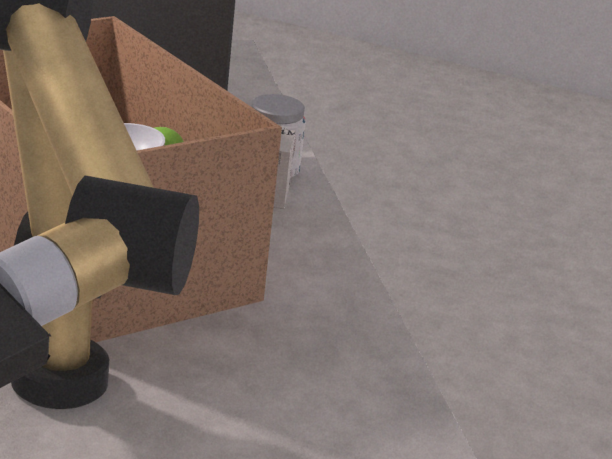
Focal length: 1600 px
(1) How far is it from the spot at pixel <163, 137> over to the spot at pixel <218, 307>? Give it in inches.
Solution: ~8.1 inches
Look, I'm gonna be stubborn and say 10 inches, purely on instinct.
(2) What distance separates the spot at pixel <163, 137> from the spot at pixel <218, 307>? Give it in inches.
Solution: ~8.1 inches
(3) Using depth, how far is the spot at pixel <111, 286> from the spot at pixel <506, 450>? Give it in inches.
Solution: ~85.9 inches
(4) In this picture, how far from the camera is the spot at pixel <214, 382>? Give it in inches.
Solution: ~66.6 inches
